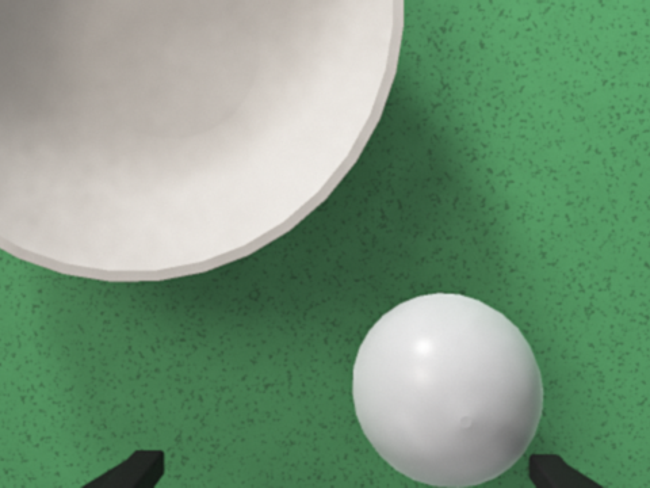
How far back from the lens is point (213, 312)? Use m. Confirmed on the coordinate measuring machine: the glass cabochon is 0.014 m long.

0.189 m

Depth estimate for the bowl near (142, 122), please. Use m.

0.183 m

